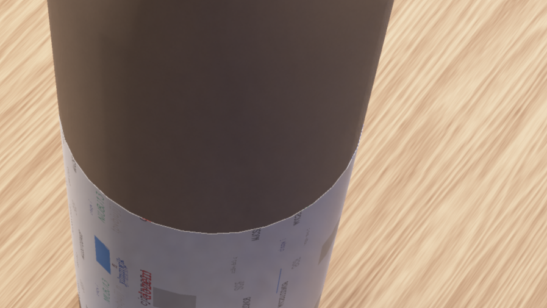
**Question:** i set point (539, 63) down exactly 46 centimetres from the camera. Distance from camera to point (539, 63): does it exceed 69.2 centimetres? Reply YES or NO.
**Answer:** NO

